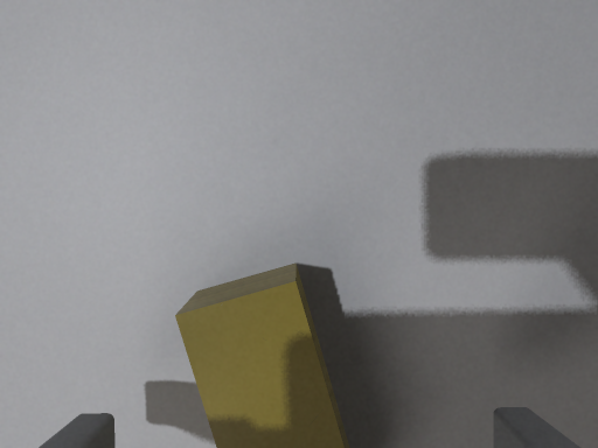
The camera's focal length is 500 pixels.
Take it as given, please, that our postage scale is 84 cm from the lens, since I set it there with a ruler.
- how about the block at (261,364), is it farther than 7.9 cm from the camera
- Yes
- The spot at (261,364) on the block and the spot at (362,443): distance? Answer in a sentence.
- The Euclidean distance from the spot at (261,364) on the block to the spot at (362,443) measures 4.8 cm.
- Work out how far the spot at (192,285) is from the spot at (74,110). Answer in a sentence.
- Going straight from the spot at (192,285) to the spot at (74,110) covers 5.5 cm.
